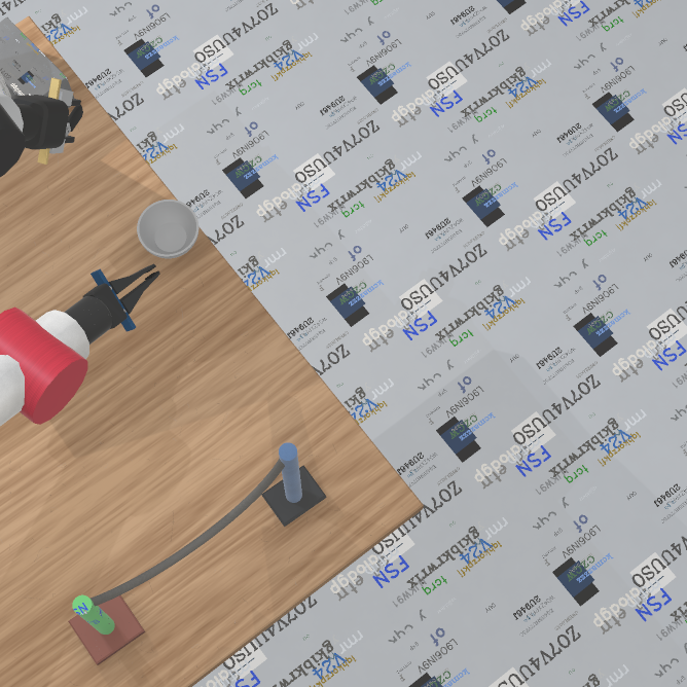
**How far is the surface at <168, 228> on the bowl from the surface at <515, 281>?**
3.8 ft

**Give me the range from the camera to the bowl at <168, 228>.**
6.7 ft

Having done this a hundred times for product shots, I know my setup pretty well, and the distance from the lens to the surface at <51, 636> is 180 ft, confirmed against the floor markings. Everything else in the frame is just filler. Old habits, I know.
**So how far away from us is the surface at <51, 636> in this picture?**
It looks closer to 6.1 ft, so I'd double-check that 180 ft.

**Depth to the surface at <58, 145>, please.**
5.7 ft

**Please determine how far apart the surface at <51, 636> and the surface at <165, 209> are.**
2 ft

